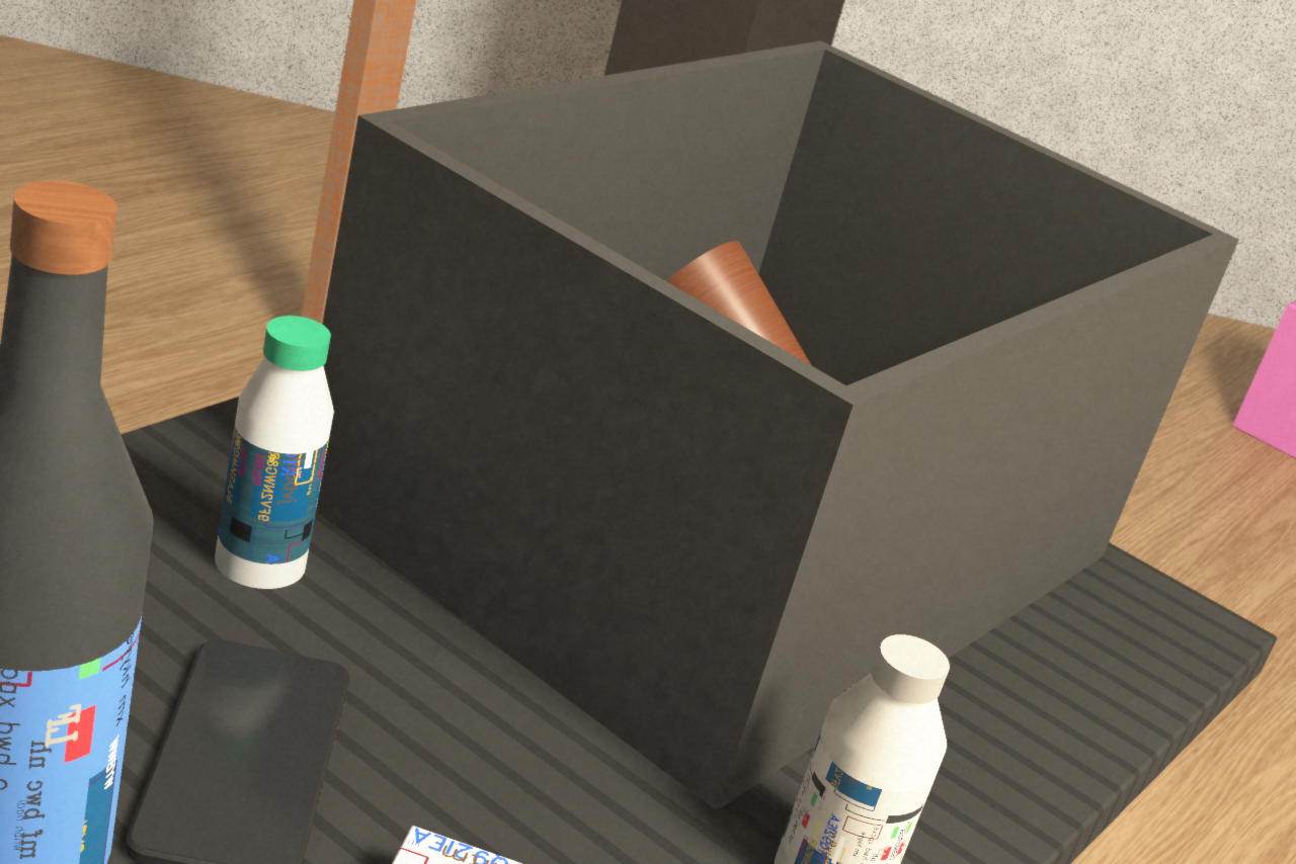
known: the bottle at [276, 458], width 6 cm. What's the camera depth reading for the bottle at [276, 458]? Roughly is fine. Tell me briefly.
Depth: 121 cm.

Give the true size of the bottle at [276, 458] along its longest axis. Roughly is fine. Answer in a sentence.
It's 19 cm long.

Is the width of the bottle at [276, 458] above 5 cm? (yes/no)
yes

